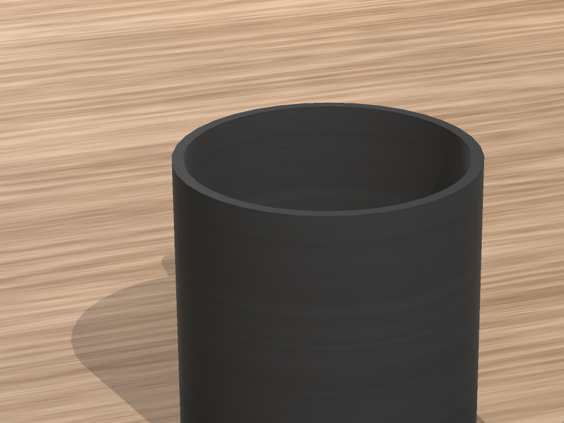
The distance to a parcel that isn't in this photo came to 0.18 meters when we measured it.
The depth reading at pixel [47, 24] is 0.89 meters.
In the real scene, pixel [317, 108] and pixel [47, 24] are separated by 0.35 meters, point to point.
